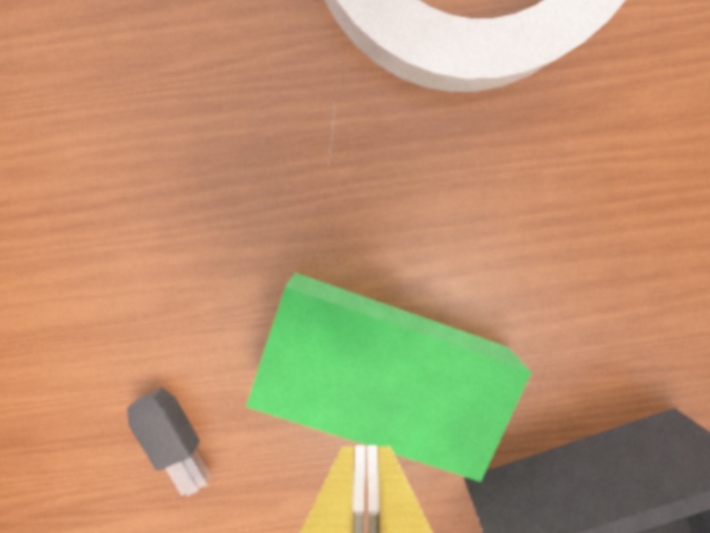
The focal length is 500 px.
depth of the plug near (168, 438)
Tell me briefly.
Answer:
I'd say 19.1 cm.
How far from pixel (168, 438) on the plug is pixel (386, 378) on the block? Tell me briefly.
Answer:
Roughly 8.9 cm in a straight line.
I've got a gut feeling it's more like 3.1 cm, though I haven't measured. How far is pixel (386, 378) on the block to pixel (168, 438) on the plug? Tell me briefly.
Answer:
They're about 8.9 cm apart.
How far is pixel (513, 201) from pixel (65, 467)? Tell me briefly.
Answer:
21.2 cm
